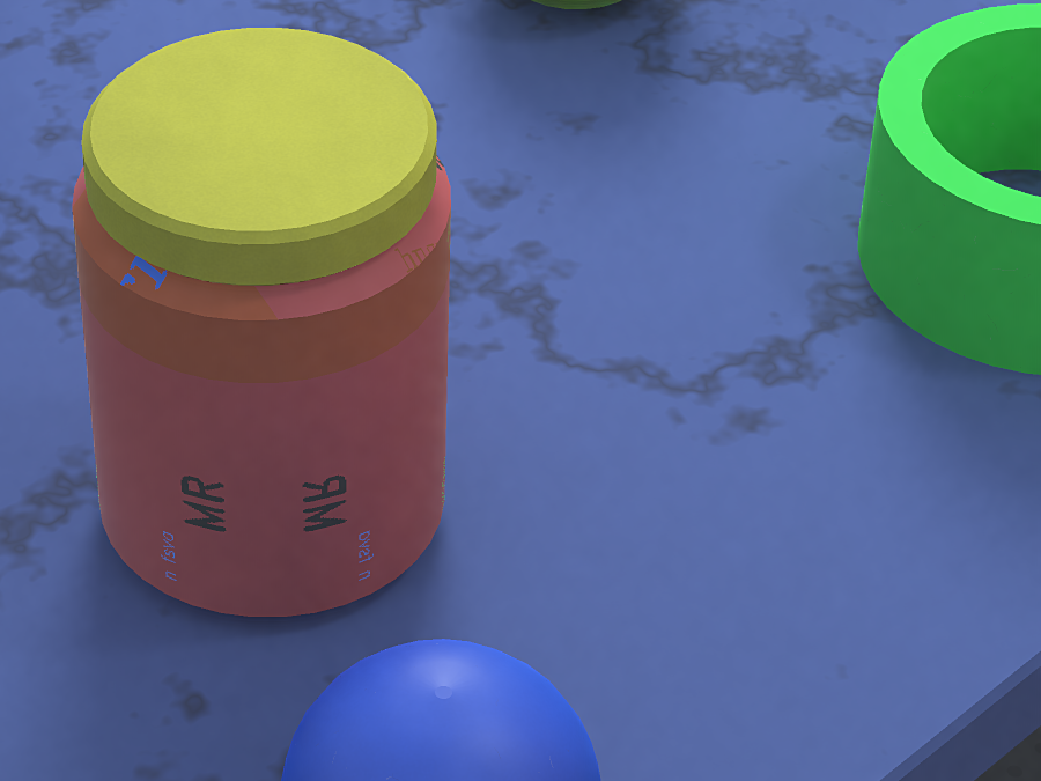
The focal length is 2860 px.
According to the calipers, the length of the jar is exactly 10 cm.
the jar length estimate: 10 cm
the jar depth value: 44.8 cm
